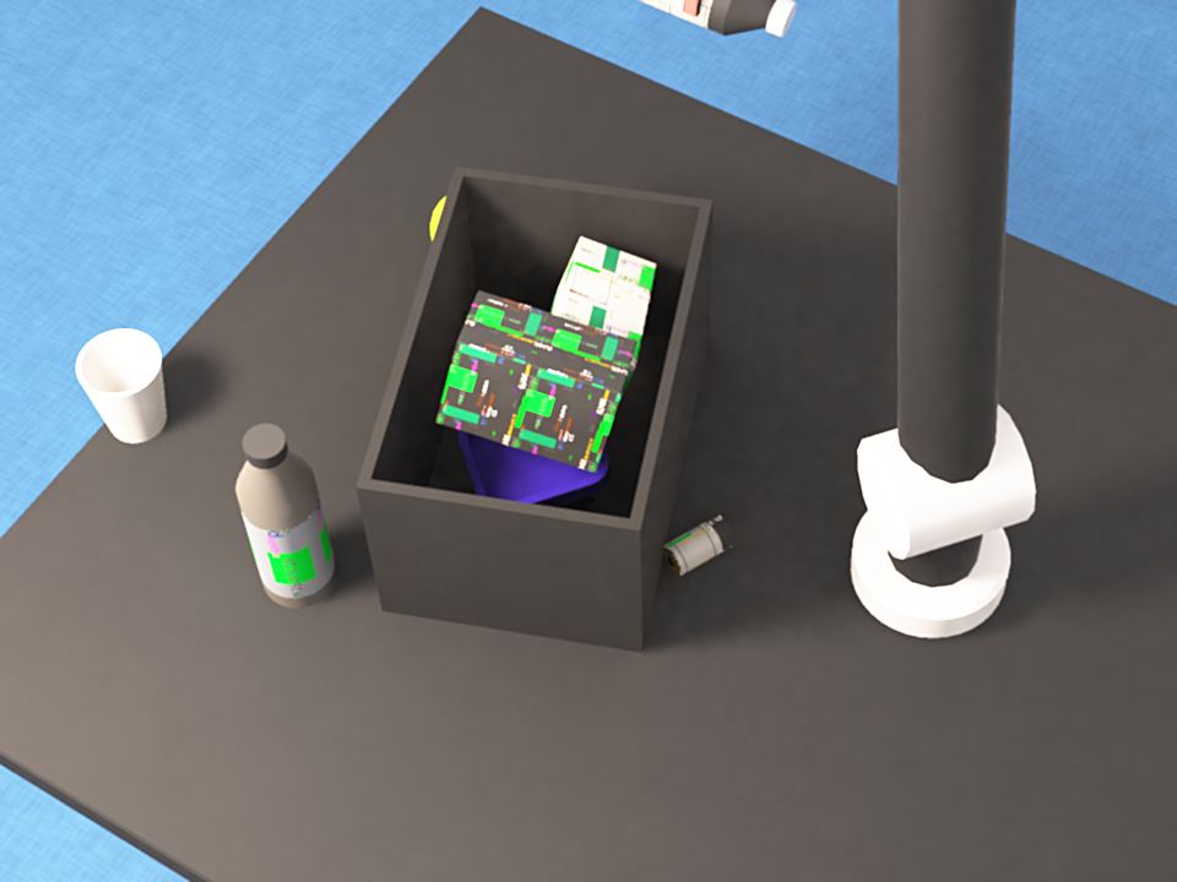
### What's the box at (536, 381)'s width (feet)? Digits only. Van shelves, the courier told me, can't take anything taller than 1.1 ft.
0.4

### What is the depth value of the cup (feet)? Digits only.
5.8

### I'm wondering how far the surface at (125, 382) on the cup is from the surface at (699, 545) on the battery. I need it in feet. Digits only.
1.6

